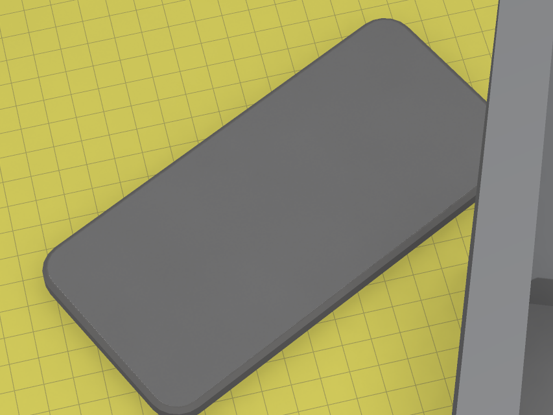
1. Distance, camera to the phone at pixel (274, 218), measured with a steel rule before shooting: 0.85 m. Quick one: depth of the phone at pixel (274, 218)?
0.85 m
